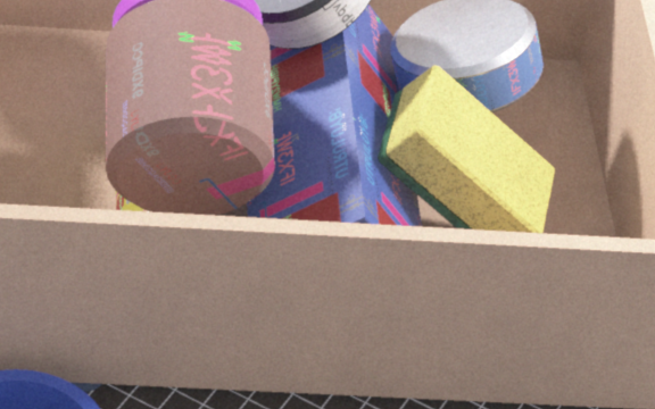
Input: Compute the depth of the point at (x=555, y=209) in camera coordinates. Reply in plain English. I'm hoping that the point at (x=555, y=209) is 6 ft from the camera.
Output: Roughly 5 ft from the viewpoint.
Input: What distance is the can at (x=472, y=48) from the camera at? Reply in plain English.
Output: Estimated at 5 ft.
